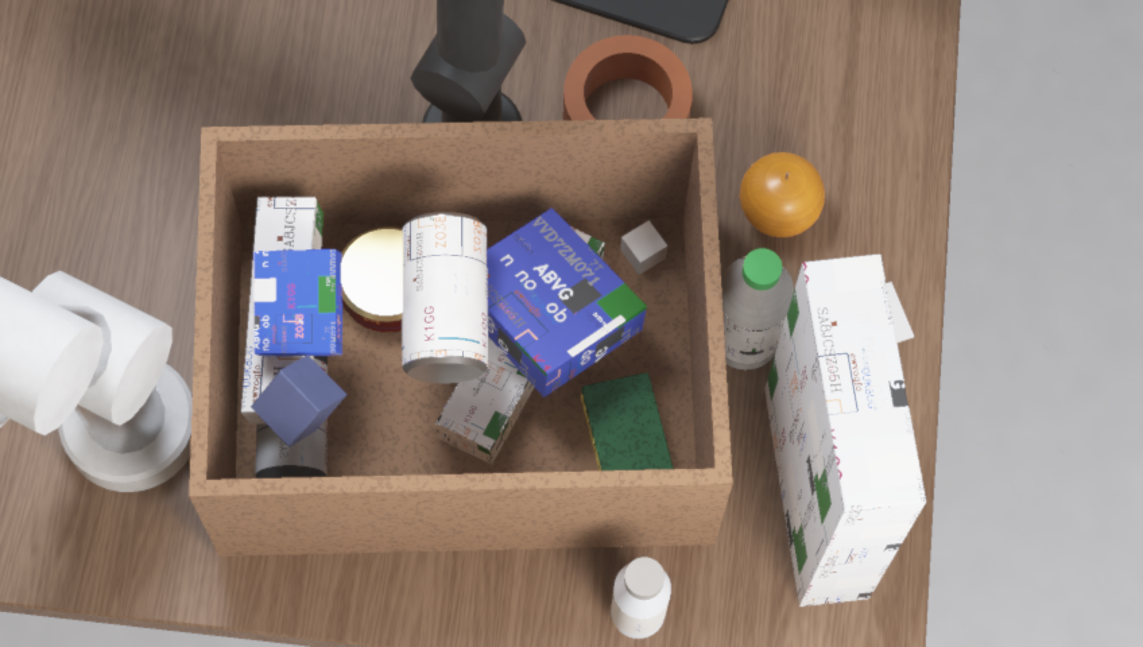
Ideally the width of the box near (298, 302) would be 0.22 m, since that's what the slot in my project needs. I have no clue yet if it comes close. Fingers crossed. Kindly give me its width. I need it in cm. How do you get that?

Depth ~ 173.6 cm
Edges: (254, 303), (341, 303)
Span in pixels = 341 - 254 = 87 px
Focal length ~ 2240 px
Physical span = depth * span in pixels / focal length = 173.6 * 87 / 2240 = 6.7 cm
